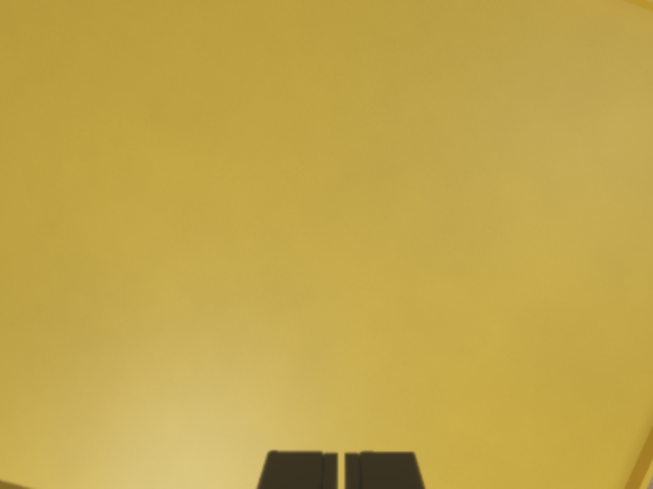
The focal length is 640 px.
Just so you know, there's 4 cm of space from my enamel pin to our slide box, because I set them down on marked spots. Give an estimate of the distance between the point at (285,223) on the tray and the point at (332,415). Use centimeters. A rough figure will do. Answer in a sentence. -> The segment joining the point at (285,223) on the tray and the point at (332,415) has a length of 7 cm.
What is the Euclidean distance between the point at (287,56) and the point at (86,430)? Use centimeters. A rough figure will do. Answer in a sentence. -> The 3D distance between the point at (287,56) and the point at (86,430) comes to 16 cm.
